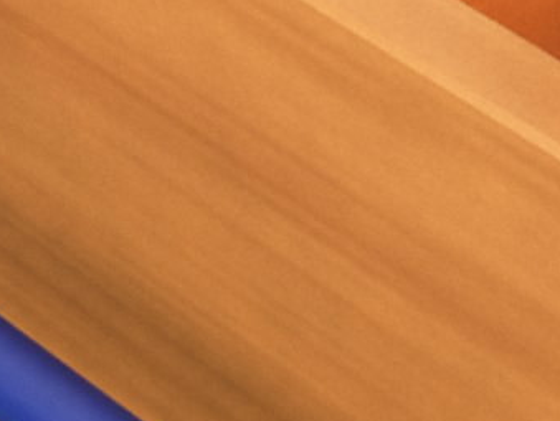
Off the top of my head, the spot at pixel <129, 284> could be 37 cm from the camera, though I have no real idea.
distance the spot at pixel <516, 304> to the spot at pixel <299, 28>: 4 cm
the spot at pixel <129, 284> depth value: 38 cm
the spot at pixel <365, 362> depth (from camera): 35 cm
